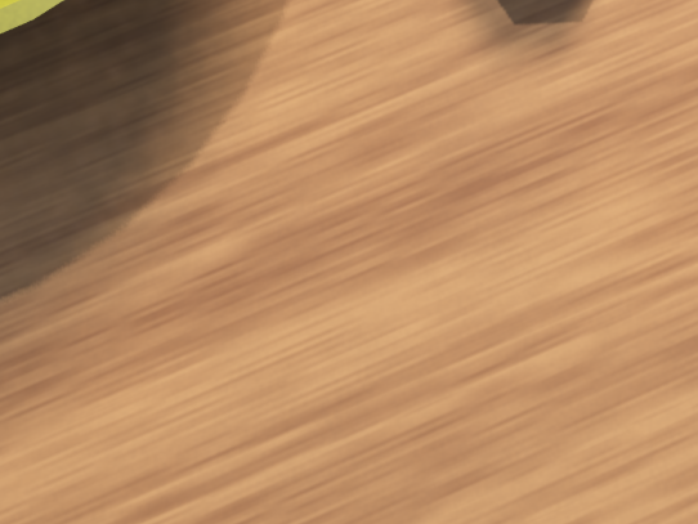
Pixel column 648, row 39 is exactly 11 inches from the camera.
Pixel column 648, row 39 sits 11 inches from the camera.
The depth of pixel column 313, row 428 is 10 inches.
